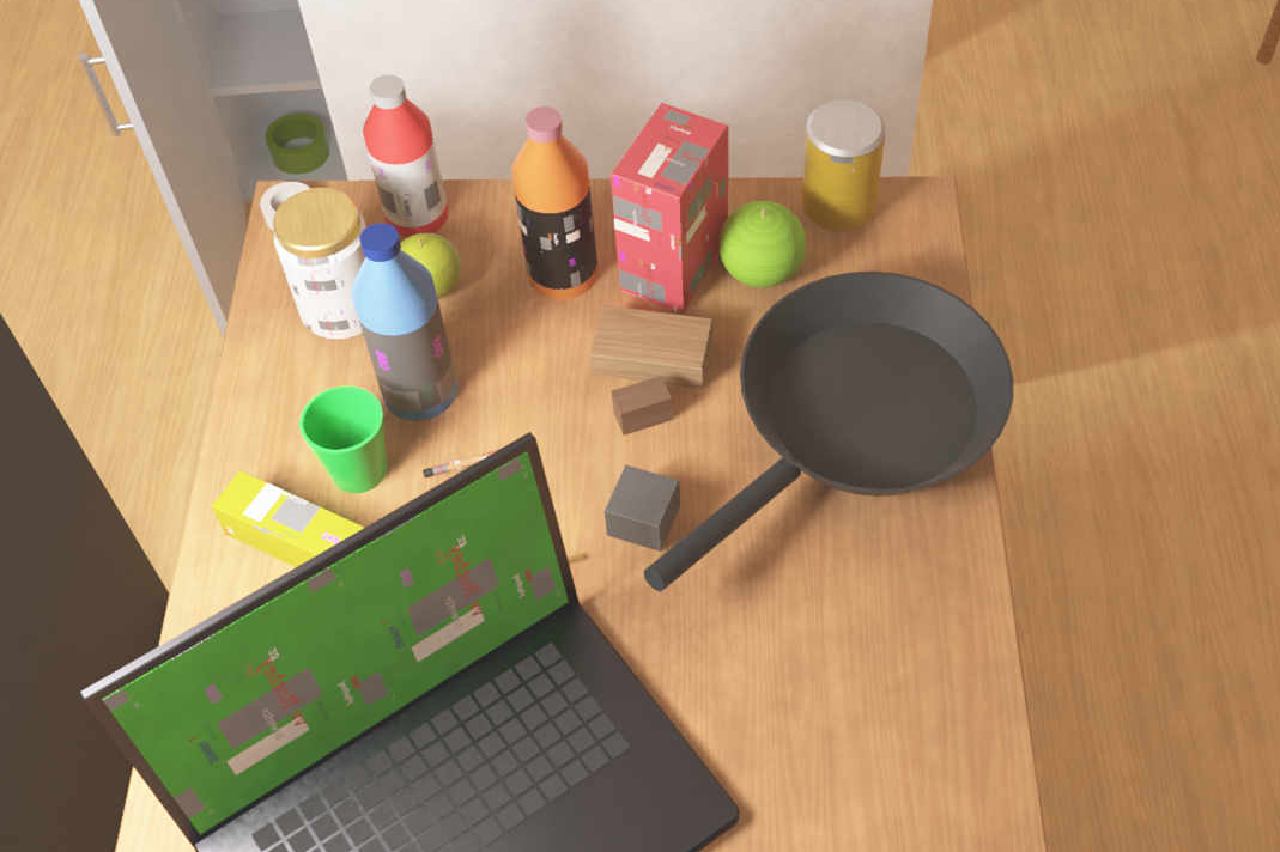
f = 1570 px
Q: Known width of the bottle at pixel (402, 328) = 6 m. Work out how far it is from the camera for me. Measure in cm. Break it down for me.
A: 6 m can't be right, so I'll go by the picture.
Actual size ≈ 6.4 cm
Edge pixels: (363, 332), (439, 310)
Size in the image = sqrt((439 - 363)^2 + (332 - 310)^2) = 79 px
Depth = focal length * actual size / size in the image = 1570 * 6.4 / 79 = 127.2 cm
